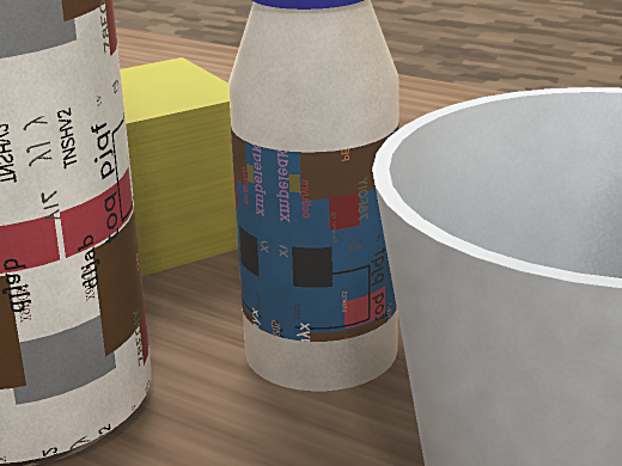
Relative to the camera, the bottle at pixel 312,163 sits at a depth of 26.6 centimeters.
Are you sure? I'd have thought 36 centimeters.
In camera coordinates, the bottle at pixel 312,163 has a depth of 26.6 centimeters.
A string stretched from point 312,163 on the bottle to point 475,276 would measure 9.8 centimeters.
